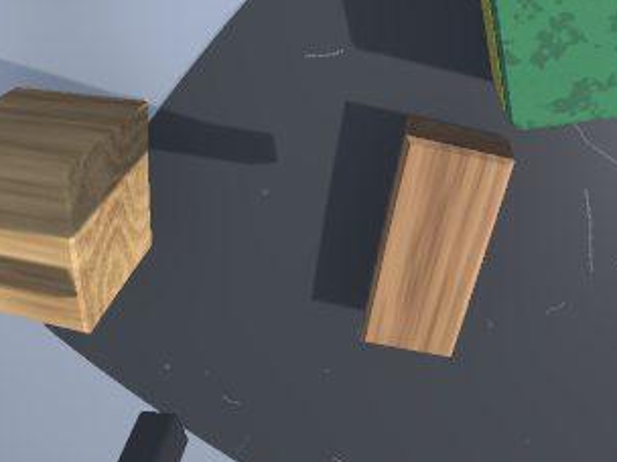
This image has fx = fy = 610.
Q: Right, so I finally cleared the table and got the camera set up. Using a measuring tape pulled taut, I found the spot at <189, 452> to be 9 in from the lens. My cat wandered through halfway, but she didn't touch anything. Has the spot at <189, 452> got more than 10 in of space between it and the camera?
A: No
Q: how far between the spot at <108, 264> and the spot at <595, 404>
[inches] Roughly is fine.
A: Straight line: 6 in.
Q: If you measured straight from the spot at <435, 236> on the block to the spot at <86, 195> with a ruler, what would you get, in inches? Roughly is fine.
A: 3 in
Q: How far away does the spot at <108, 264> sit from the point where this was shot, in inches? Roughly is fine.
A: The depth is 6 in.
